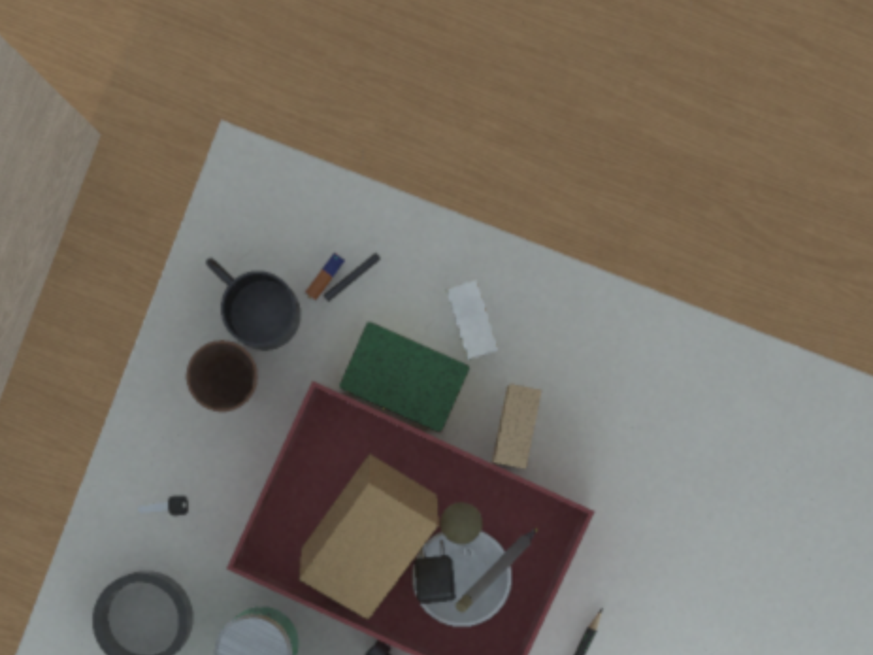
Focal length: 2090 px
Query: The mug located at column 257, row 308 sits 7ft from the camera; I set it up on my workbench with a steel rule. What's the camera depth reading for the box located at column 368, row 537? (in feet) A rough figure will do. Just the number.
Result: 7
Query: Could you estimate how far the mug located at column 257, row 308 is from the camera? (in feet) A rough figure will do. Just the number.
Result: 7
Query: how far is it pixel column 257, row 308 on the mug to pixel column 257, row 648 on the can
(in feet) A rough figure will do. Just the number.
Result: 1
